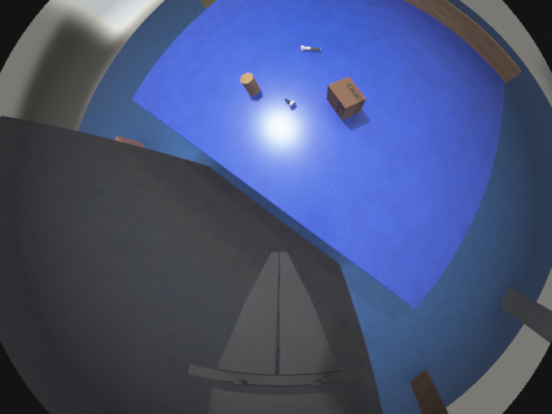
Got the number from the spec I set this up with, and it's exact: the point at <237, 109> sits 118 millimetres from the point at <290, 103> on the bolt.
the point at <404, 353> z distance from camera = 961 millimetres
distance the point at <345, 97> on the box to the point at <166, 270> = 409 millimetres
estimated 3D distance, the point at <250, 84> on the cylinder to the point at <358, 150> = 248 millimetres
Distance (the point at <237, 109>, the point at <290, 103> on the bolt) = 118 millimetres
